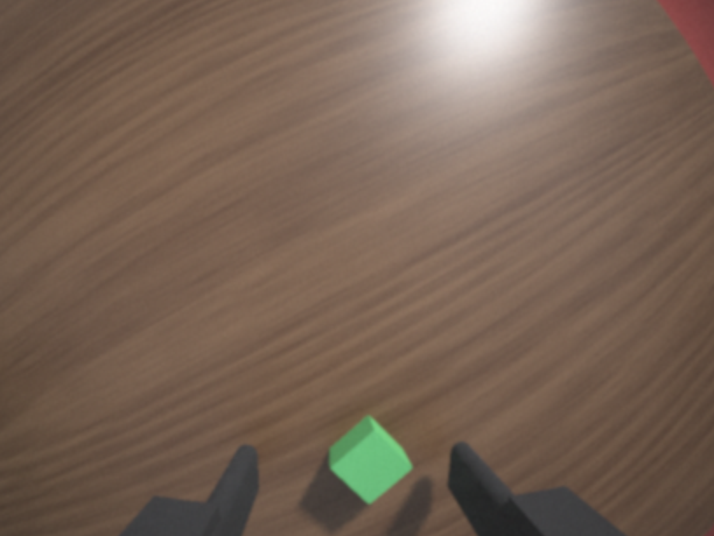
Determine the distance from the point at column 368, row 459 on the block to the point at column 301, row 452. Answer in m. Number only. 0.034
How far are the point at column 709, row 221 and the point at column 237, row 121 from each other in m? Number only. 0.276
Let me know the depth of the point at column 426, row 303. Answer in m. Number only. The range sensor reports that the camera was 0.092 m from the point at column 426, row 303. 0.092
